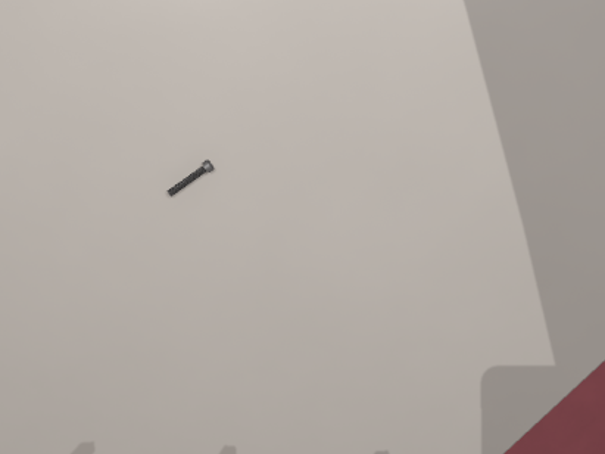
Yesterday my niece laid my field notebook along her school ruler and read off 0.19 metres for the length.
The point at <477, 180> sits 0.384 metres from the camera.
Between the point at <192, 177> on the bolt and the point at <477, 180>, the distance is 0.145 metres.
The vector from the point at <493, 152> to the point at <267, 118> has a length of 0.116 metres.
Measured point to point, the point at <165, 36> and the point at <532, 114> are 0.185 metres apart.
